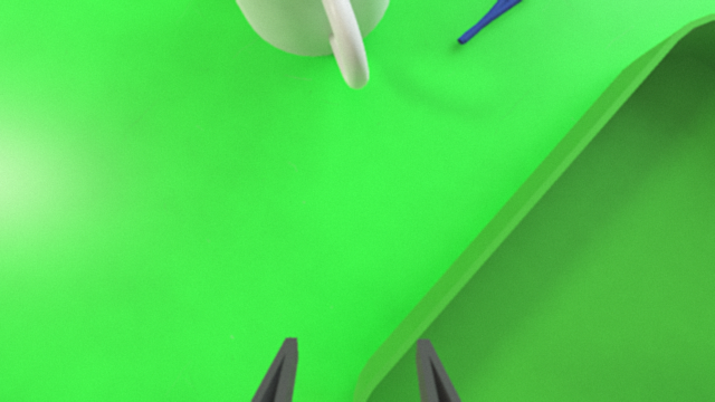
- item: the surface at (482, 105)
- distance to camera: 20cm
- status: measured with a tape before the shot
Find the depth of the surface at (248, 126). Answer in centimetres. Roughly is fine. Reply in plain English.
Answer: The camera is 20cm from the surface at (248, 126).
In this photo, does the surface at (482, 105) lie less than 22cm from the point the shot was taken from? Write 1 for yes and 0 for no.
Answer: 1
